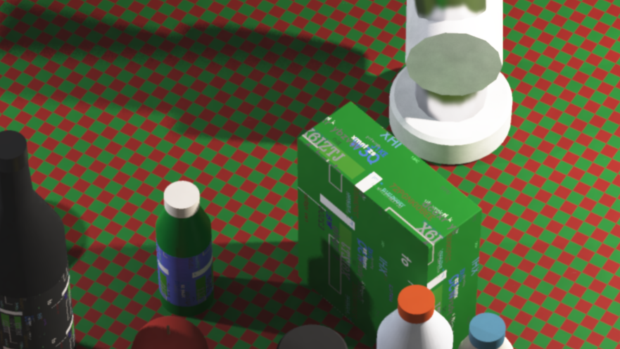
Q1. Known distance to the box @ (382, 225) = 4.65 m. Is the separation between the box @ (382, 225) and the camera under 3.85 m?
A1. no

